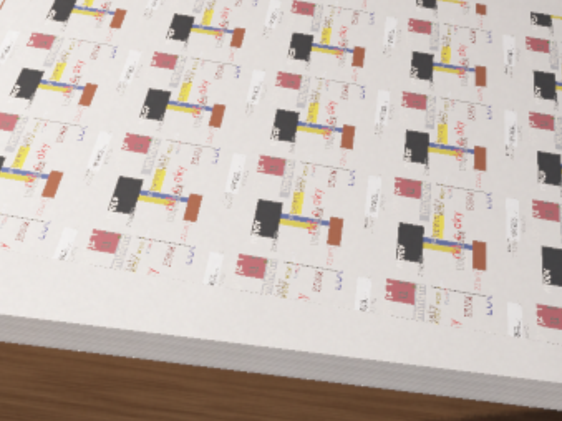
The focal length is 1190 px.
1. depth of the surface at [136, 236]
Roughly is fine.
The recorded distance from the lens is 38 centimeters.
38 centimeters, going by the figure you gave.
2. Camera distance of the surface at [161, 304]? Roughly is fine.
The camera is 36 centimeters from the surface at [161, 304].
